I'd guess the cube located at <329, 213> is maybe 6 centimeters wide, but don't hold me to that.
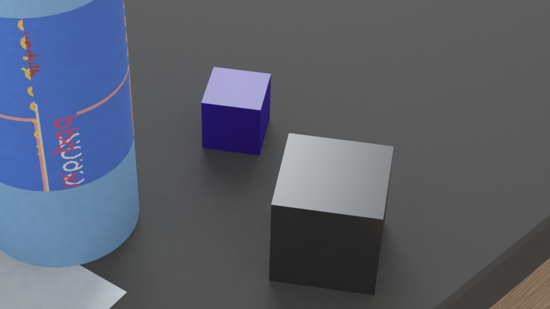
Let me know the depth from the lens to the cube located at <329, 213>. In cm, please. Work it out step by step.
True size ≈ 4.0 cm
Opposite edges: (271, 206), (384, 221)
Size in pixels = √((384 − 271)² + (221 − 206)²) = 114 px
Focal length ≈ 1180 px
Distance = focal length × true size / size in pixels = 1180 × 4.0 / 114 = 41.4 cm
